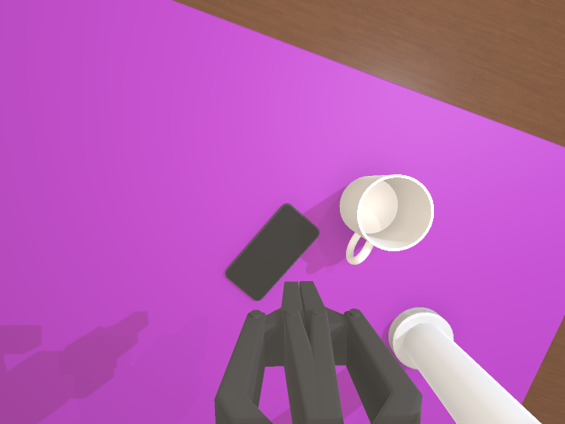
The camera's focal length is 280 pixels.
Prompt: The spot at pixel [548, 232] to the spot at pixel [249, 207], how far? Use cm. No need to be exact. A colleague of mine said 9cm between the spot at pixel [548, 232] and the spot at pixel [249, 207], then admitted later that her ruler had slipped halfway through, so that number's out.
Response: About 44cm.

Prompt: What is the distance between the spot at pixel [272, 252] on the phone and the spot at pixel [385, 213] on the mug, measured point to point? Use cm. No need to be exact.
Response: roughly 17cm

